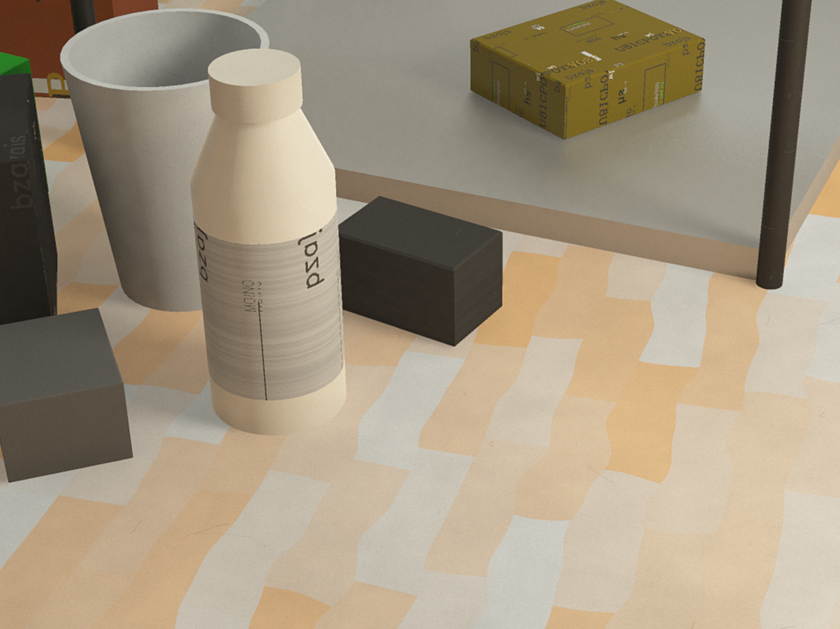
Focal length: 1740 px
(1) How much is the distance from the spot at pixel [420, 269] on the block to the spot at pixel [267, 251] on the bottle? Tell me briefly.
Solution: It's about 9.1 centimeters.
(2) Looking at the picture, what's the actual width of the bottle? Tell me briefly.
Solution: Probably around 4.8 centimeters.
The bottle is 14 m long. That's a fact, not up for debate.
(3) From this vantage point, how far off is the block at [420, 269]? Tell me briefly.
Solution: Its depth is about 64.6 centimeters.
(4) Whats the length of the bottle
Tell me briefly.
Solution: 14 m can't be right. It looks like about 13.5 centimeters.
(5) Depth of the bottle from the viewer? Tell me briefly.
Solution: I'd say 57.2 centimeters.
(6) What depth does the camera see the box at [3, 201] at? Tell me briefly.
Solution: I'd estimate 62.4 centimeters.
